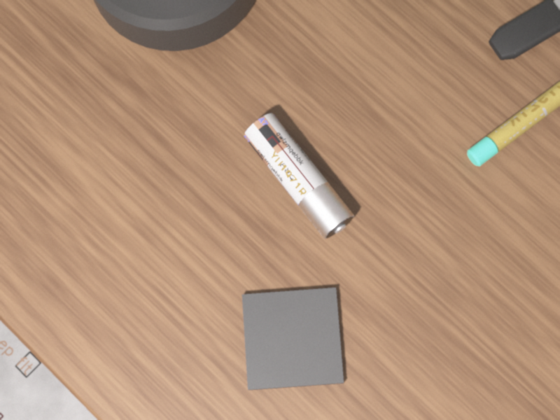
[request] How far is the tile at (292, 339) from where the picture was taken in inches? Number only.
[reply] 19.8
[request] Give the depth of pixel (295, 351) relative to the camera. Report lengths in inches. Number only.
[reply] 19.8
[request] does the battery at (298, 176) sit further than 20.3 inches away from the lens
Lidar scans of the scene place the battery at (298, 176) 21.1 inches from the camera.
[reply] yes
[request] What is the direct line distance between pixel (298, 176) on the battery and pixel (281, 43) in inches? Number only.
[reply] 3.2
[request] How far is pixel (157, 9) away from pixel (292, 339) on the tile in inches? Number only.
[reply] 7.1
